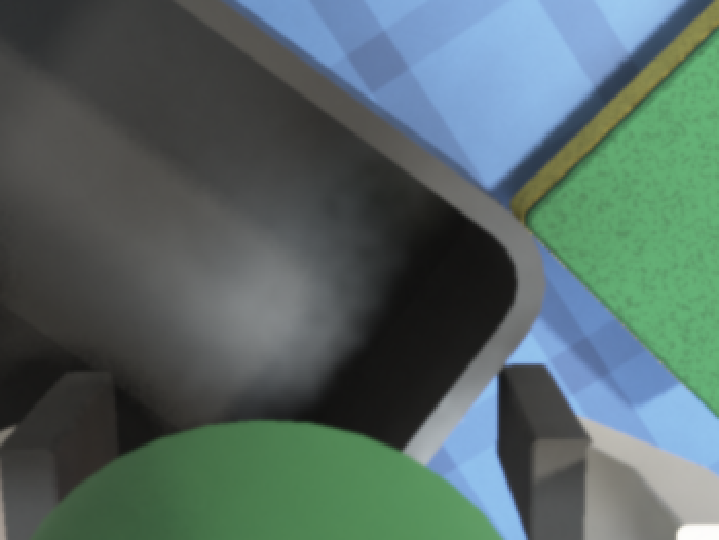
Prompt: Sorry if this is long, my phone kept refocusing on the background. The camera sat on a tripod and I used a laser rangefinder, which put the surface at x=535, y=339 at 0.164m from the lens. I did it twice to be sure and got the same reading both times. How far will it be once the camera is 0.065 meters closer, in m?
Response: Going by the figure you gave, it's 0.099 meters.

